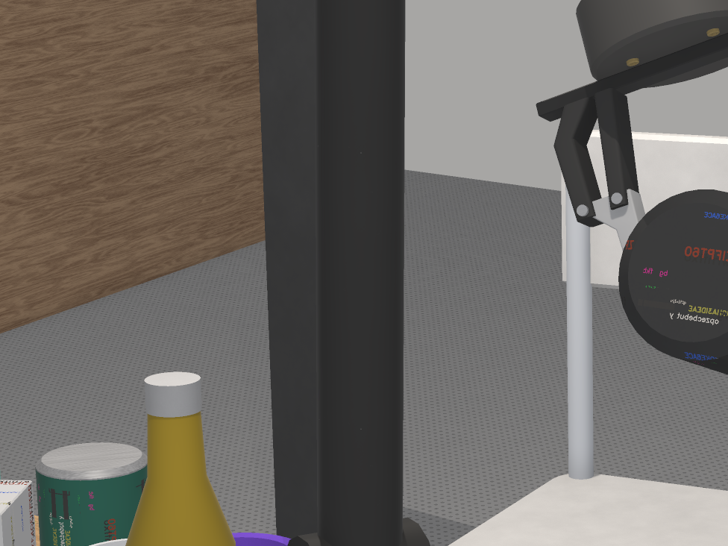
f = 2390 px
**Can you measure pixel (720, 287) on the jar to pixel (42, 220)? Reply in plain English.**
That's roughly 476.9 centimetres.

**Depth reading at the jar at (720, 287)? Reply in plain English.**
About 85.6 centimetres from the camera.

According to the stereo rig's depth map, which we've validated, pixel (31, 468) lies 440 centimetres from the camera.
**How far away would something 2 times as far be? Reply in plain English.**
That comes to 880 centimetres.

